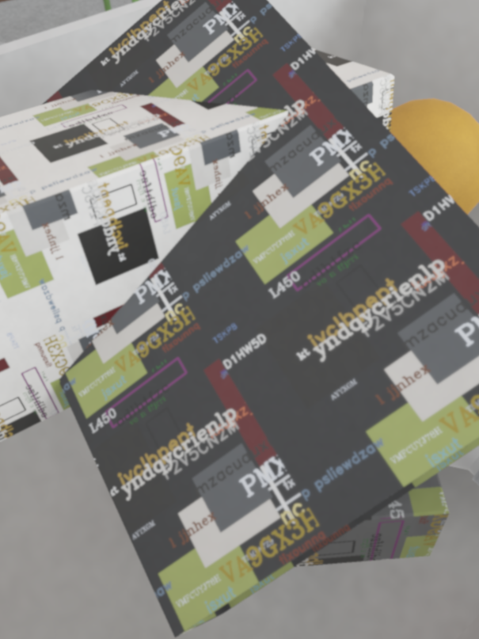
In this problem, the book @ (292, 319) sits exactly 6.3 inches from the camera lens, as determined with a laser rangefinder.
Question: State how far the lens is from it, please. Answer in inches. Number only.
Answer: 6.3

